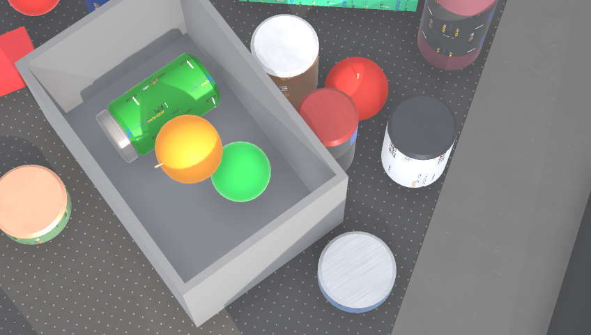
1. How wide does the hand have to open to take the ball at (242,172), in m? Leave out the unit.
0.06
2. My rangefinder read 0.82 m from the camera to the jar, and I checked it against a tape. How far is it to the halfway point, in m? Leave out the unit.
0.41
